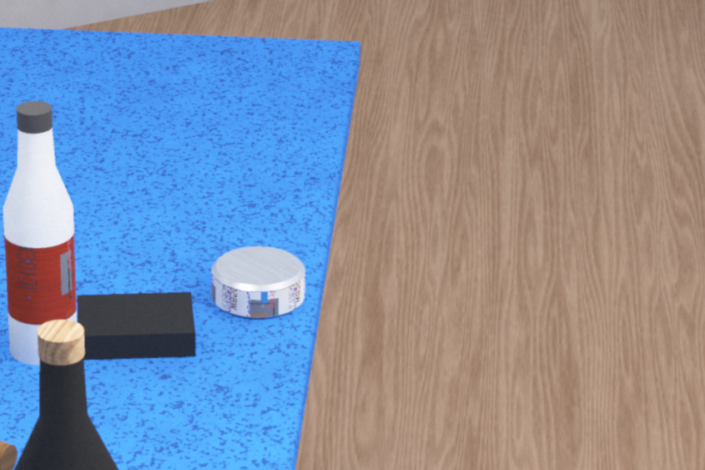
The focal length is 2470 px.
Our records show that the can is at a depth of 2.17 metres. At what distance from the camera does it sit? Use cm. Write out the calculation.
Depth ≈ 217.0 cm (your figure)
Answer: 217.0 cm
